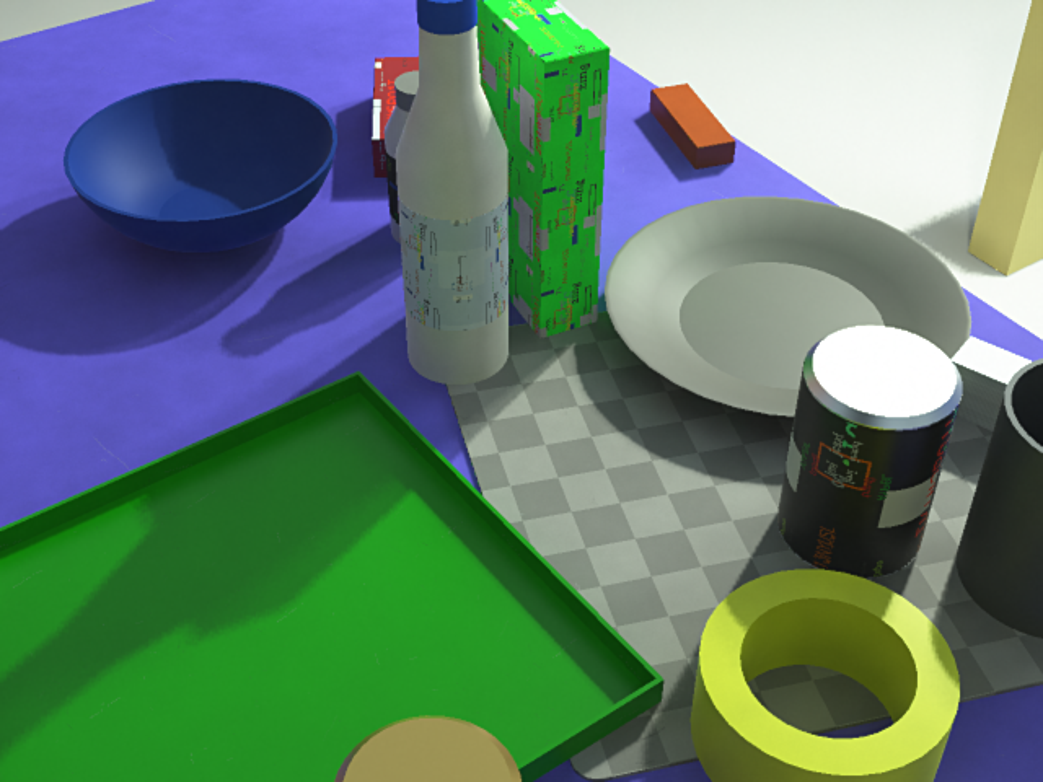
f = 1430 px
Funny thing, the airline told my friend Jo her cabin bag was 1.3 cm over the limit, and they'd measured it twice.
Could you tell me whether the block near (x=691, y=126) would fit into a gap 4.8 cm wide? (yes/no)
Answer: yes
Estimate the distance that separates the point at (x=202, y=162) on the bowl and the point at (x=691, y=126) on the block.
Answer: About 34.6 cm.
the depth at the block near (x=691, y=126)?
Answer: Around 102 cm.
